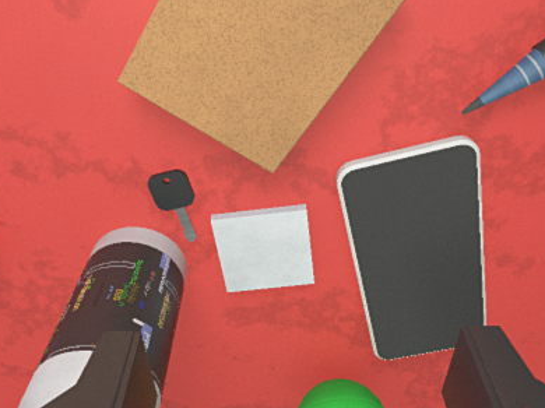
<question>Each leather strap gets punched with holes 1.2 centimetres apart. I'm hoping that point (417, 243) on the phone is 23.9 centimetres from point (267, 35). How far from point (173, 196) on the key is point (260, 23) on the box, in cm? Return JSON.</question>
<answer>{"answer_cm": 11}</answer>
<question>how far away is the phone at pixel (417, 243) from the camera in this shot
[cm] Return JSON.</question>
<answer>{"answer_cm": 29.5}</answer>
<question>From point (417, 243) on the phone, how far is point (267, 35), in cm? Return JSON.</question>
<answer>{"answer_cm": 15}</answer>
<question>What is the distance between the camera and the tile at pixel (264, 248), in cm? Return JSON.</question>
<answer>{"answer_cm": 29.8}</answer>
